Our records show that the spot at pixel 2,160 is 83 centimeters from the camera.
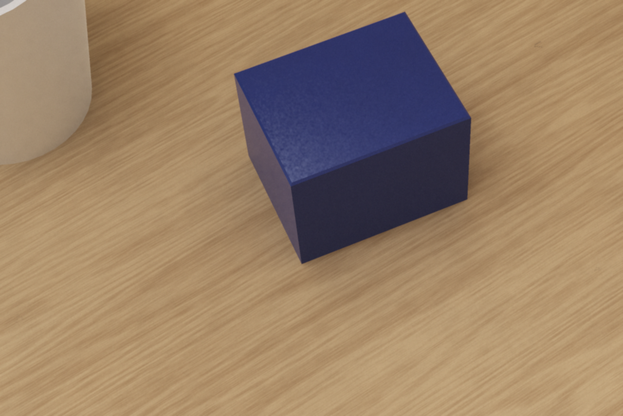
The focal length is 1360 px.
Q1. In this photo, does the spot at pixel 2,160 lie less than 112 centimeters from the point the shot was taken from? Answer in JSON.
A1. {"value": true}

